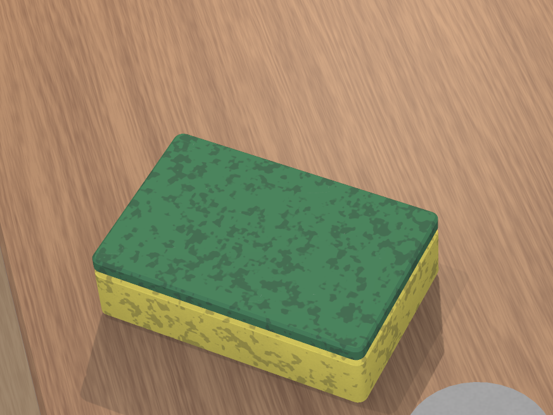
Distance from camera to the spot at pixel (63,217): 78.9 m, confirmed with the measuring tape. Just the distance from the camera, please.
That 78.9 m doesn't fit this picture. I'd estimate 78.9 centimetres.
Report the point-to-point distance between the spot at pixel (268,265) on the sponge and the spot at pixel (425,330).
roughly 5.9 centimetres
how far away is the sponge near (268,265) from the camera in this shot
Roughly 72.9 centimetres from the viewpoint.
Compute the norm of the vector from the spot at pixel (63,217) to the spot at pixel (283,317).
Estimated: 11.2 centimetres.
